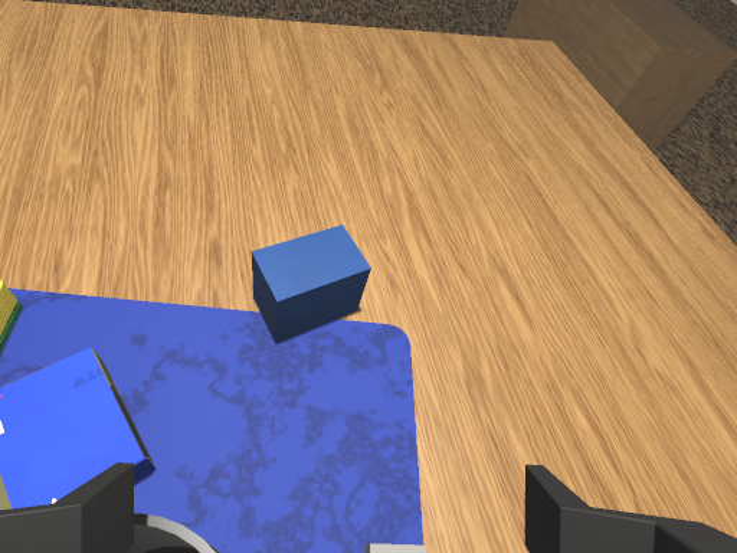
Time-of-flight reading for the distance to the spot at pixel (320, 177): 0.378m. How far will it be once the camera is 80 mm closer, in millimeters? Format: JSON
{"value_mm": 298}
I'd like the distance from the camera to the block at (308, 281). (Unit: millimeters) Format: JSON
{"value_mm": 251}
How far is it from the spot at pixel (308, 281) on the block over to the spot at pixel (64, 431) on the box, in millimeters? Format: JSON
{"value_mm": 139}
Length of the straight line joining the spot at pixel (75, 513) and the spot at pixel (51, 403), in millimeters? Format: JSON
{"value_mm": 149}
